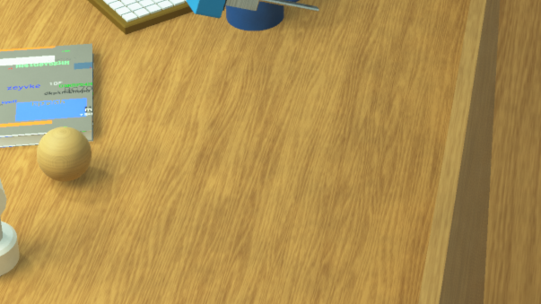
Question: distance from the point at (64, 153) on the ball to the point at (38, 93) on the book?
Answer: 0.2 metres

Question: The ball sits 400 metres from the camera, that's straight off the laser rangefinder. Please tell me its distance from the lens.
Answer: It looks closer to 2.03 metres, so I'd double-check that 400 metres.

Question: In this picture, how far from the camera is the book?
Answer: 2.21 metres

